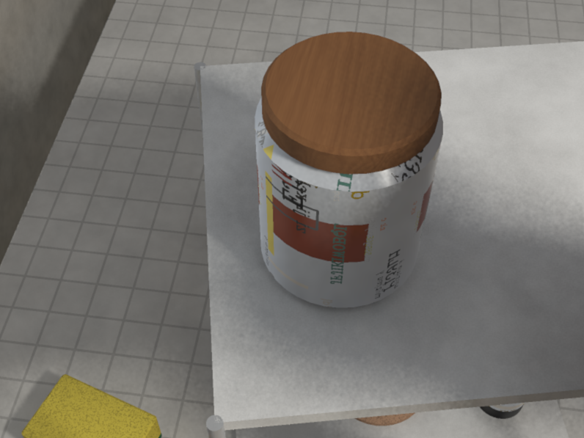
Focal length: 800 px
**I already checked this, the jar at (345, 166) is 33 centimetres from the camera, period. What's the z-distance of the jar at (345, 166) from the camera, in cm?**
33

